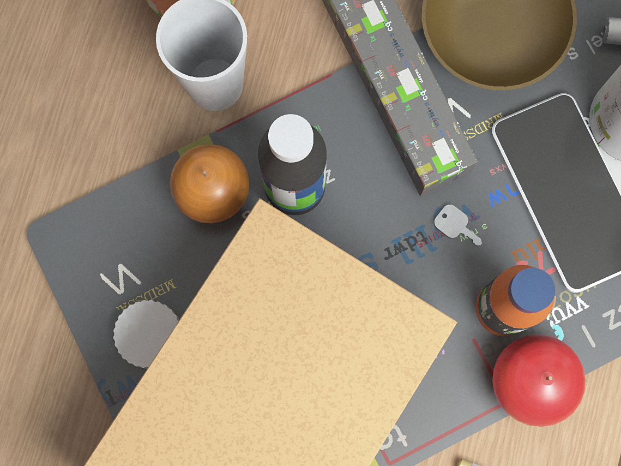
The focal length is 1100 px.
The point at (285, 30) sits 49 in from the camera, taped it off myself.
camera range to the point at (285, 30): 49 in
